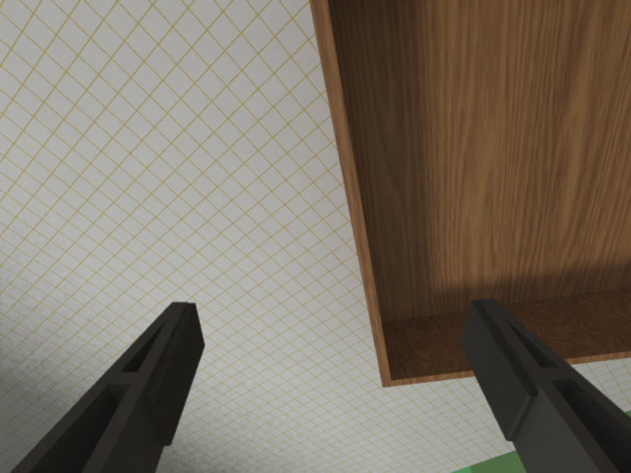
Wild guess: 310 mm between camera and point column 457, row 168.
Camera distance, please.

246 mm

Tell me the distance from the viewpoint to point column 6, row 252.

294 mm

